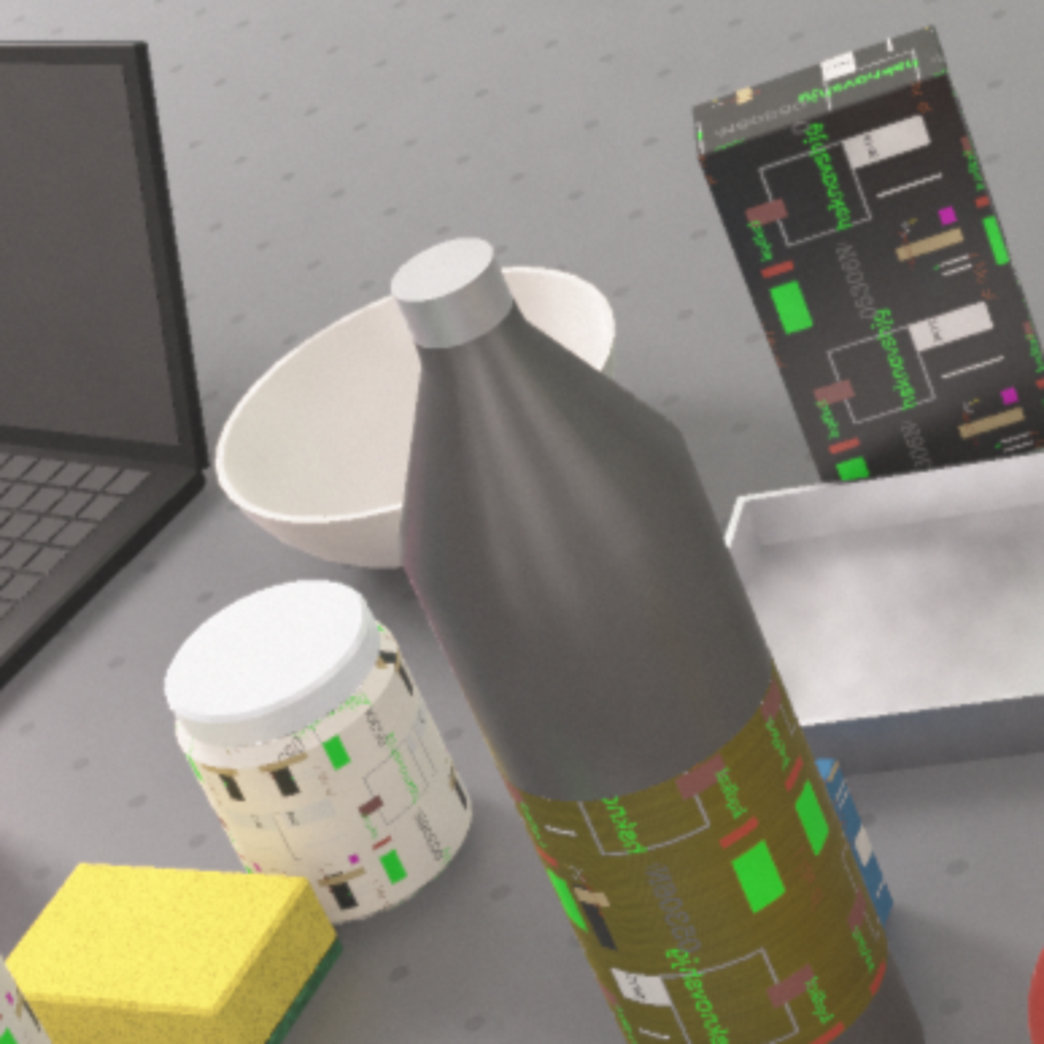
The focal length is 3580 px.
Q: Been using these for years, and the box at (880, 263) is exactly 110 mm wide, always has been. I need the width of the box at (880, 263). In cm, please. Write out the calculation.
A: Physical span ≈ 11.0 cm (from the question)
There's nothing to calculate: the width is 11.0 cm.
